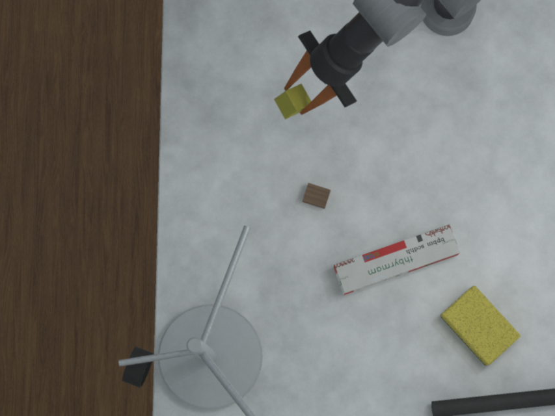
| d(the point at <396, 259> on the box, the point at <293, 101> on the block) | 0.31 m. |
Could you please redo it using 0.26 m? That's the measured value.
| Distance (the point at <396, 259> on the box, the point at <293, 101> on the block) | 0.26 m. |
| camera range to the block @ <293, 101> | 1.57 m. |
